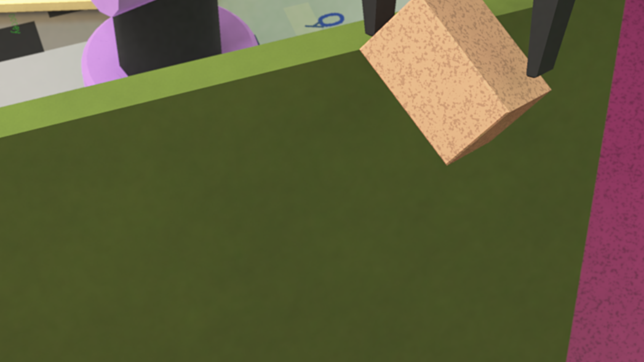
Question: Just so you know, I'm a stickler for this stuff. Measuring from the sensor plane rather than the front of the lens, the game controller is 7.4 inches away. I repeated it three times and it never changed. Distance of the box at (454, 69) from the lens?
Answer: 28.2 inches

